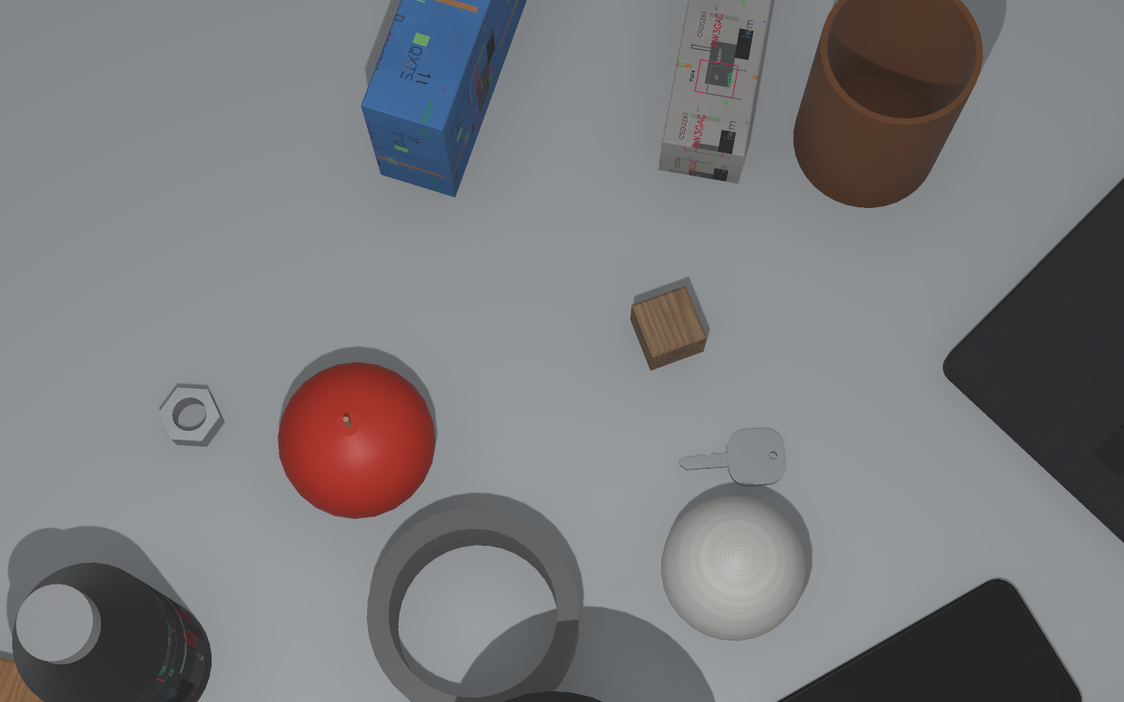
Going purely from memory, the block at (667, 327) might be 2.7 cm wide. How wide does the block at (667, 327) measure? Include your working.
Distance from the camera ≈ 90.3 cm
Endpoints: (637, 339), (698, 316)
Span in the image = √((698 - 637)² + (339 - 316)²) = 65 px
Focal length ≈ 1890 px
Actual span = distance from the camera × span in the image / focal length = 90.3 × 65 / 1890 = 3.1 cm
